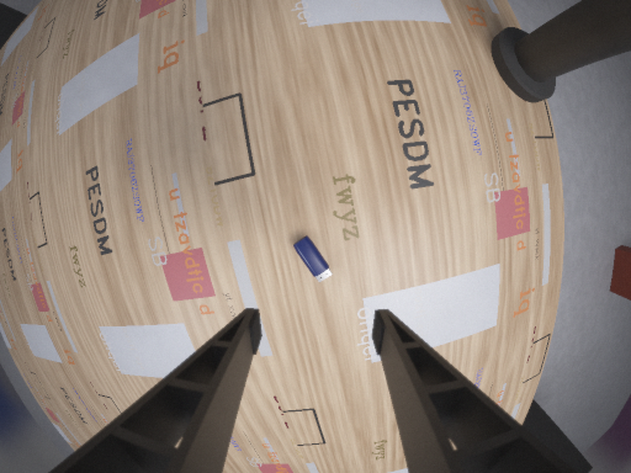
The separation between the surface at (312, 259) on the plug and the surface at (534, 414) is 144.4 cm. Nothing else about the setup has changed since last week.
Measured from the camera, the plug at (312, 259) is 21 cm away.
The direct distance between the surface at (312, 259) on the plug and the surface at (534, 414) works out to 144.4 cm.
